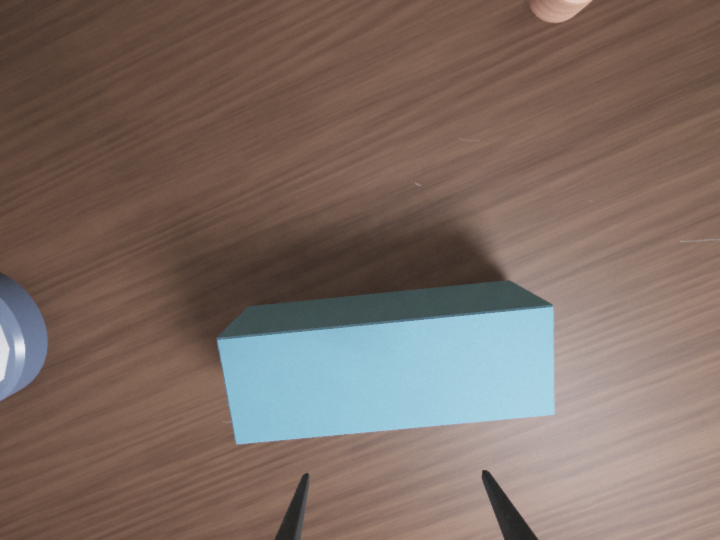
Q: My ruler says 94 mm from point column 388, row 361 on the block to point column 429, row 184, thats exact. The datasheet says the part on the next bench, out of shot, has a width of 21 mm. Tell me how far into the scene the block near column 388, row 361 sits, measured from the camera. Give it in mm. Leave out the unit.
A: 168
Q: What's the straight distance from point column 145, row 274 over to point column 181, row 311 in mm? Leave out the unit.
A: 27
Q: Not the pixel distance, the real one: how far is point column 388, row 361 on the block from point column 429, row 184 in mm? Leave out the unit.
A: 94
